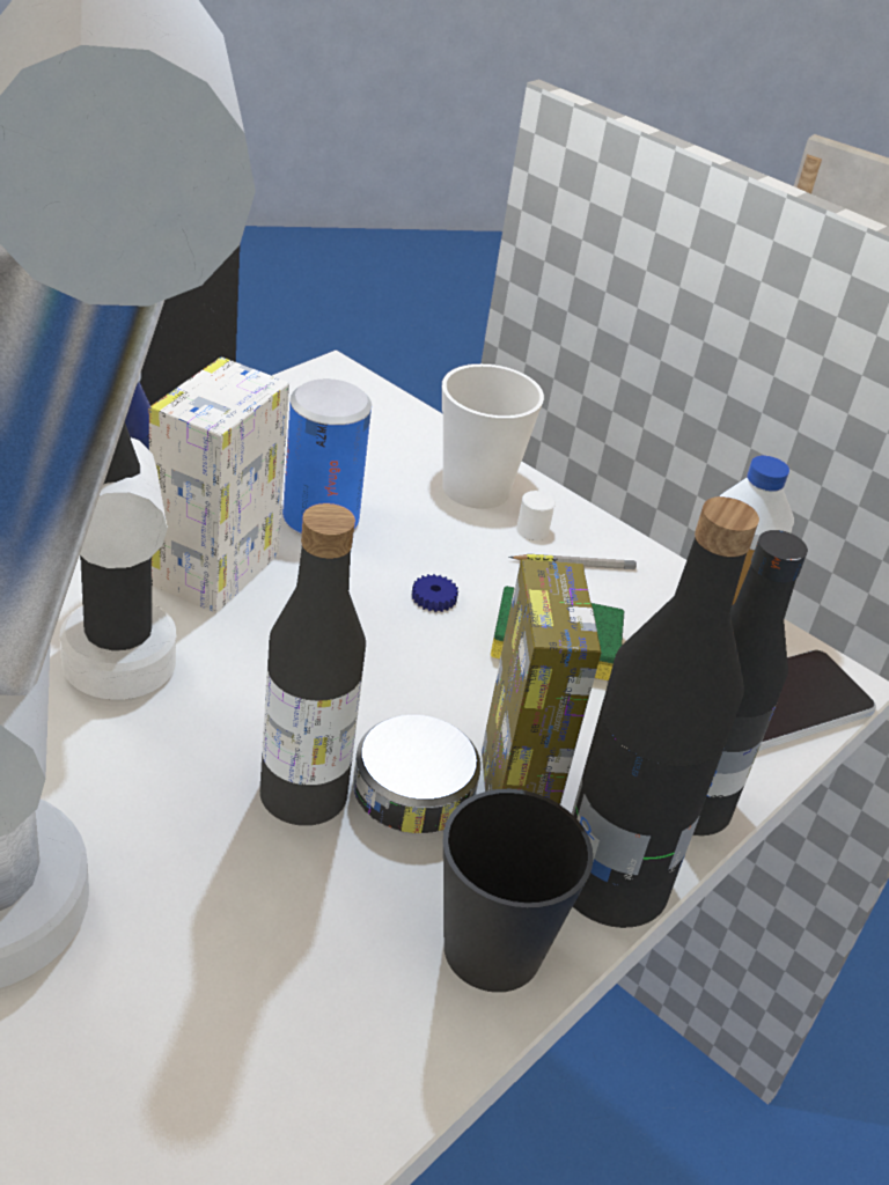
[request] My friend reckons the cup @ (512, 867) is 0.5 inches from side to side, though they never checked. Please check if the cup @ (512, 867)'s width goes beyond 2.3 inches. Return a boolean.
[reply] True
